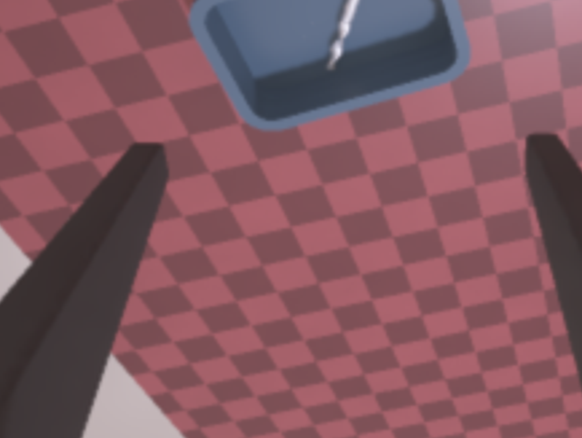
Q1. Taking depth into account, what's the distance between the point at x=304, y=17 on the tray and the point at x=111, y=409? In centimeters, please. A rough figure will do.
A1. 233 cm

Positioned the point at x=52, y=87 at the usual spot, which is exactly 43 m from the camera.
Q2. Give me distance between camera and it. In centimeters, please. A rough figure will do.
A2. 43 m can't be right. It looks like about 43 cm.

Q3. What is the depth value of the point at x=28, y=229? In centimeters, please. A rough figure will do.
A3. 52 cm

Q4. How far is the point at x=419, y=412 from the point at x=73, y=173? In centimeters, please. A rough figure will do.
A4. 39 cm

